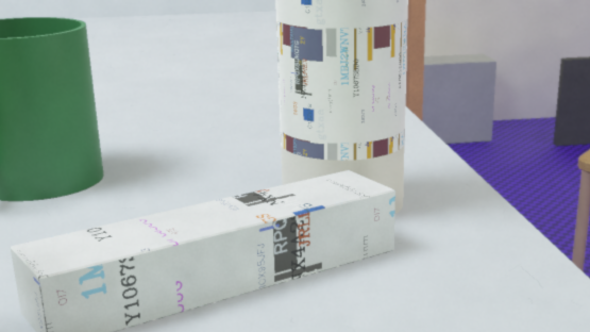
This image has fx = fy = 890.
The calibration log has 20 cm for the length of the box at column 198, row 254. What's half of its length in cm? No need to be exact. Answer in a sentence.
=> Going by the figure you gave, it's 10 cm.
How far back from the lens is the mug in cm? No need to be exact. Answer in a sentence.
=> The mug is at a depth of 56 cm.
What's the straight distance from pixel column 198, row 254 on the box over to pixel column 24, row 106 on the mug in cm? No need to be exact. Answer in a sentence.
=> A straight line from pixel column 198, row 254 on the box to pixel column 24, row 106 on the mug would be 21 cm long.
